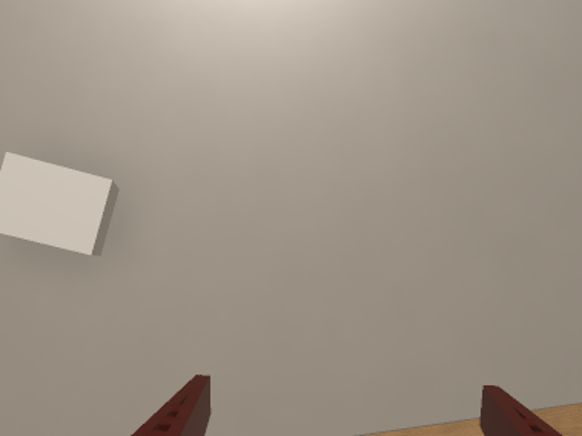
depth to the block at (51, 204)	39 cm
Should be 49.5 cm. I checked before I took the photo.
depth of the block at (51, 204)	49.5 cm
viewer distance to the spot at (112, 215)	56.9 cm
